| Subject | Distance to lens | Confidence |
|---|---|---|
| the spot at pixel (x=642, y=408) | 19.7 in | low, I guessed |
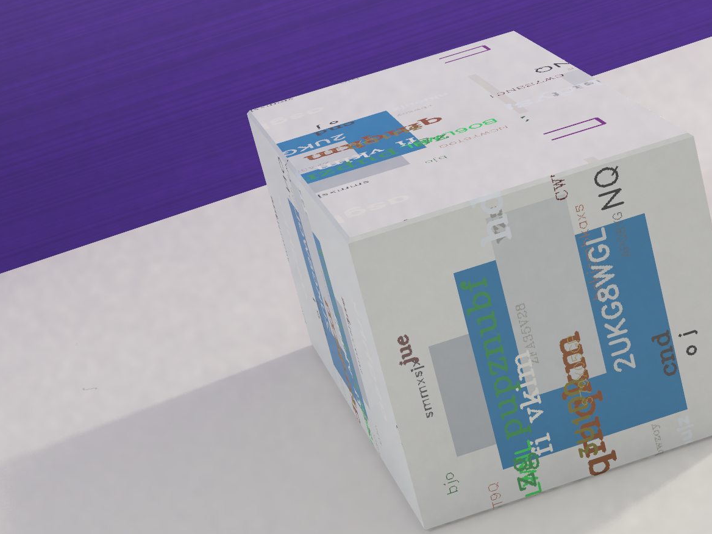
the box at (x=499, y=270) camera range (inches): 16
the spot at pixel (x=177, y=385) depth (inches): 21
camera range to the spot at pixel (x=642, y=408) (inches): 16.6
